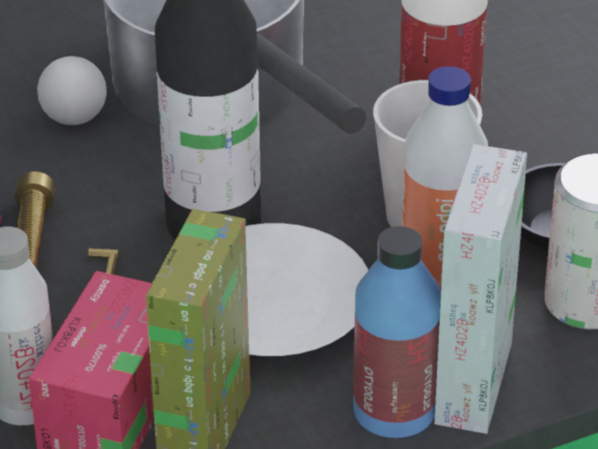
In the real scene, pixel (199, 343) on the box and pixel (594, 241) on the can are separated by 32 cm, point to point.
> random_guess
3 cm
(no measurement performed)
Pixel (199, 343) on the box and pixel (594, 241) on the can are 32 cm apart.
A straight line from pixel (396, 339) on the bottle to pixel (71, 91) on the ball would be 44 cm long.
